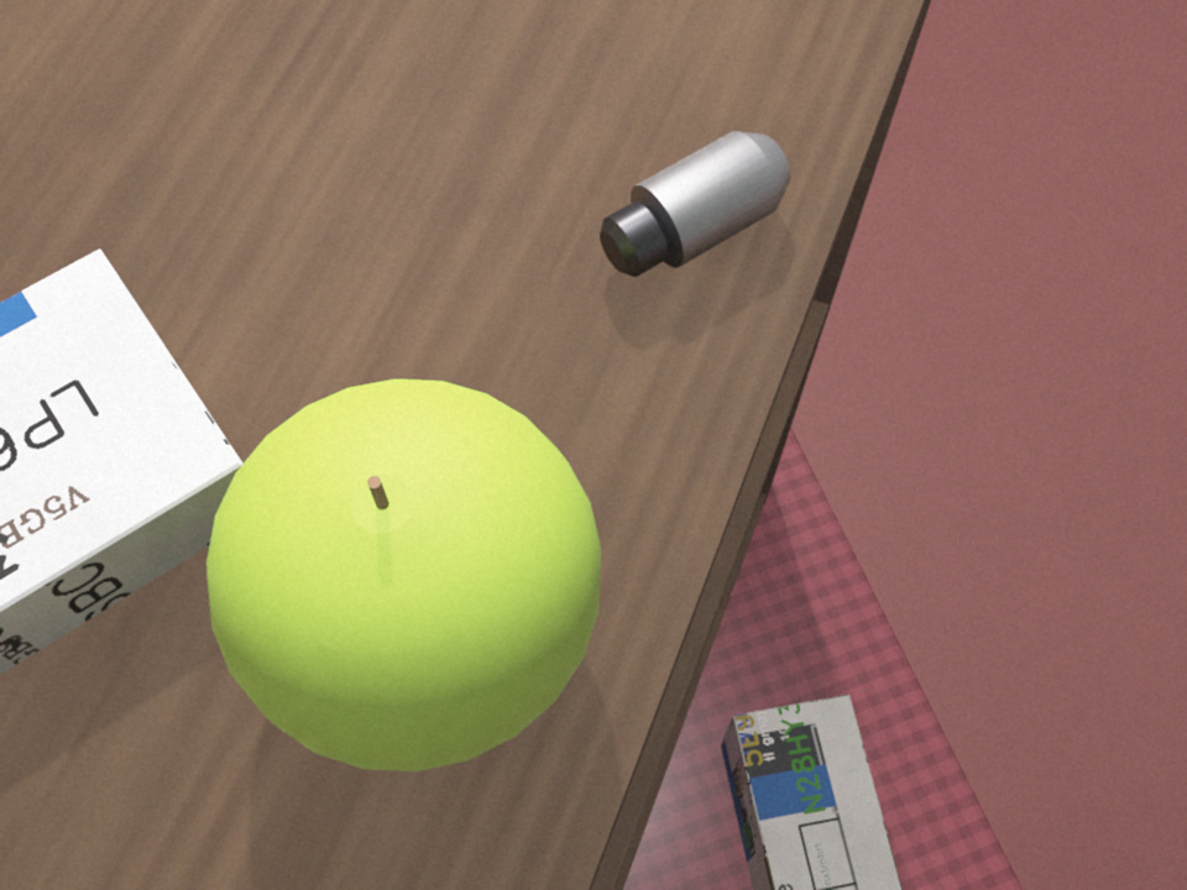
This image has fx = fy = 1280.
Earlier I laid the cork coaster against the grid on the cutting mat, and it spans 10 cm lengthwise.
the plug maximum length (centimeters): 5
